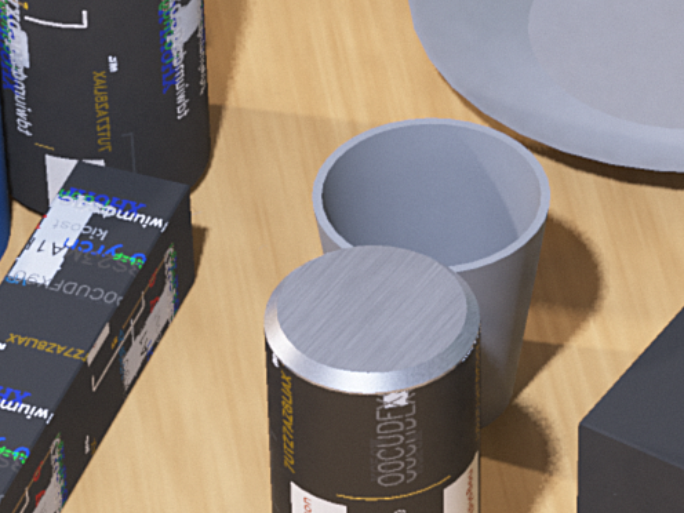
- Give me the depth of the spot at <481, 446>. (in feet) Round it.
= 5
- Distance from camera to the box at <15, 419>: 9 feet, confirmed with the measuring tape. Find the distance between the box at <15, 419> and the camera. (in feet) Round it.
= 9
